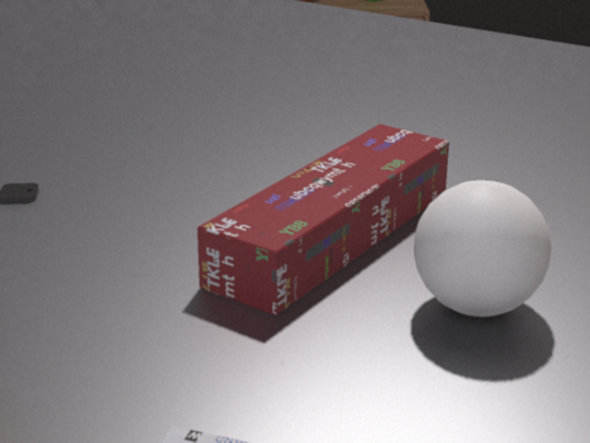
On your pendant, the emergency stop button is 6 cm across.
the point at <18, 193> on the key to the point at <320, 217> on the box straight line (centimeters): 21
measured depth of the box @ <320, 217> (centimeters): 58
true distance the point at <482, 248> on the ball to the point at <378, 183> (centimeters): 11
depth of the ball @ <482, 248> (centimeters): 52
